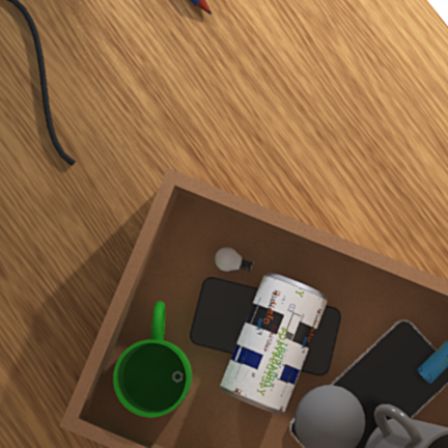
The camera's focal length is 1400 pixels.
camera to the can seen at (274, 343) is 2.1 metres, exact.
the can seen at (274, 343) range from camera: 2.1 metres.
